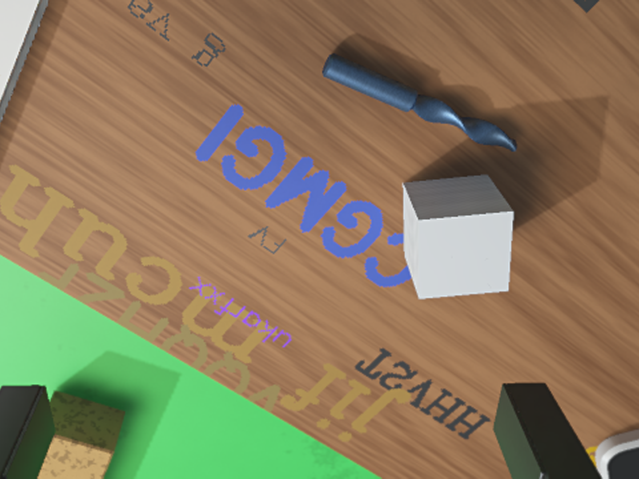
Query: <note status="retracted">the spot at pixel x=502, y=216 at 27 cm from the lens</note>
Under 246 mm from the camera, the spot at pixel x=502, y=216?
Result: yes
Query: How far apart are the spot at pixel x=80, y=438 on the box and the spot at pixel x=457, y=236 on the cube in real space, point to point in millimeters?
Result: approximately 154 mm
